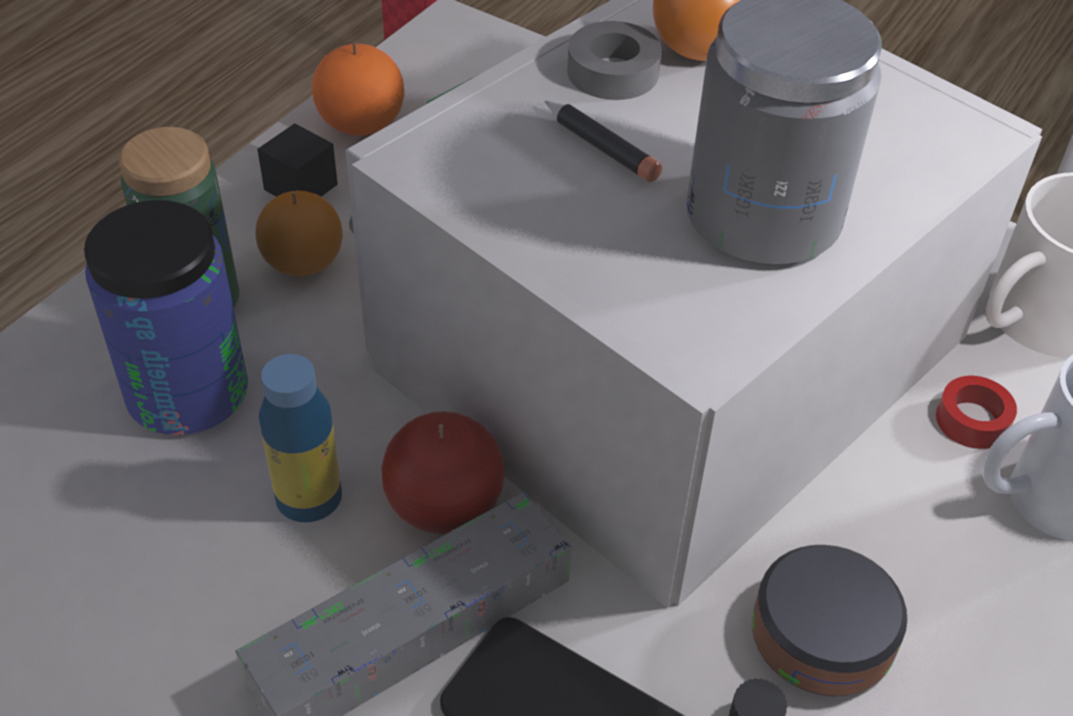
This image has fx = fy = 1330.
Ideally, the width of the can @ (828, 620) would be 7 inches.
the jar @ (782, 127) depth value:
26 inches
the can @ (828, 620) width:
3 inches
